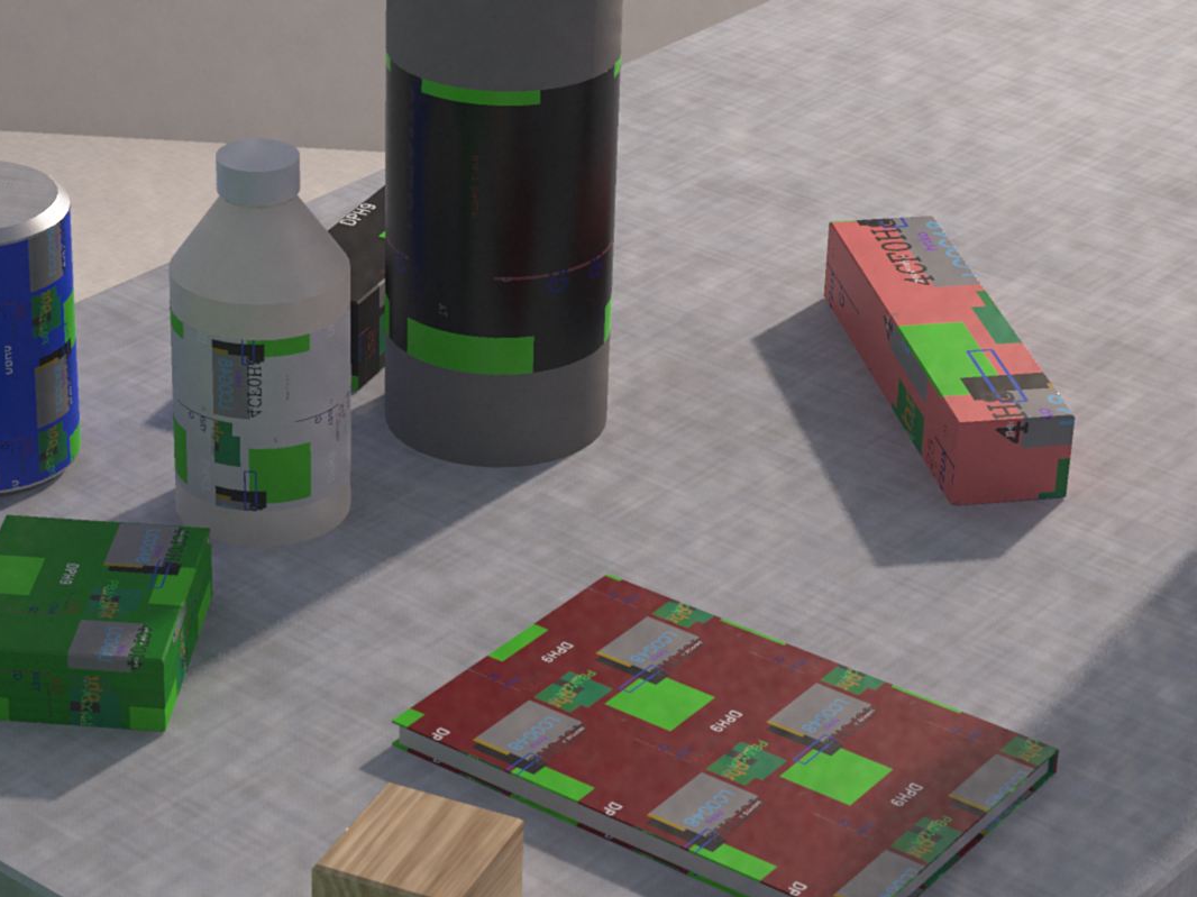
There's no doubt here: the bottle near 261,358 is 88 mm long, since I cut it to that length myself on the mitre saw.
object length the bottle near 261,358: 88 mm
